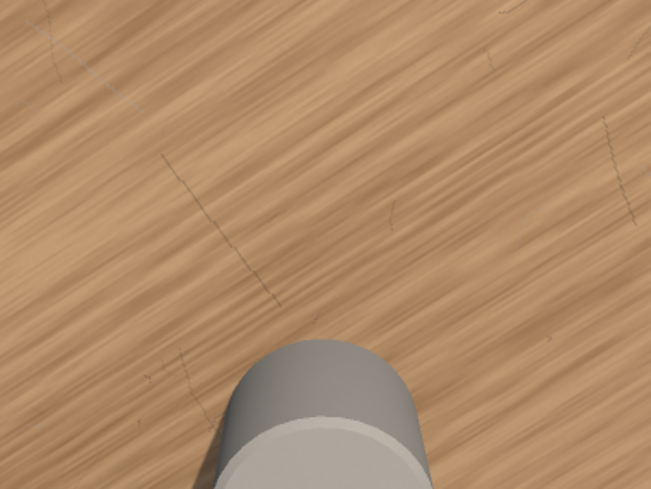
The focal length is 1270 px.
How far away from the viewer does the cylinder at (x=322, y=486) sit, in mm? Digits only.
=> 169
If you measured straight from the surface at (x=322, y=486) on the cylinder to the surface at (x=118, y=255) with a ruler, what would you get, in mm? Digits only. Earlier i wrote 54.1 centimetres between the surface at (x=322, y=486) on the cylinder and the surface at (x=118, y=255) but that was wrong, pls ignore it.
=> 53
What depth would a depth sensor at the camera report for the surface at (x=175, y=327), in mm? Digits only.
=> 200
